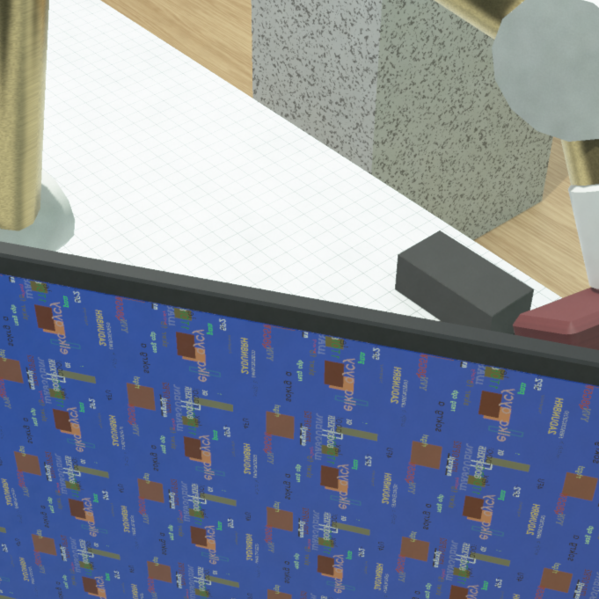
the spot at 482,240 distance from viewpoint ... 2.433 metres
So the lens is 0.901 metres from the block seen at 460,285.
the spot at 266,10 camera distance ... 1.949 metres
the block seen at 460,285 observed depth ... 0.901 metres
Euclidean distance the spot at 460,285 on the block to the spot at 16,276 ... 0.557 metres
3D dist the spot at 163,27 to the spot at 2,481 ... 2.524 metres
